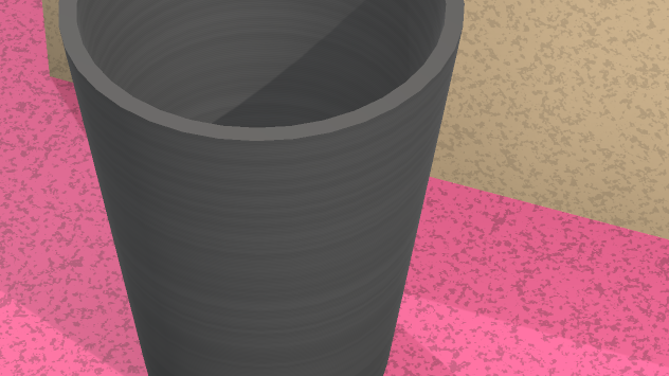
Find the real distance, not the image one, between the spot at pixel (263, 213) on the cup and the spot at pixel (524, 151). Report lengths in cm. 10.1
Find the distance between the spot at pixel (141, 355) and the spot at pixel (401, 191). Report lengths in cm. 7.7
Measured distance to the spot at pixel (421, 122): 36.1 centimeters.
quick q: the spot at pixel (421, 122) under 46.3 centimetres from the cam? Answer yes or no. Yes.
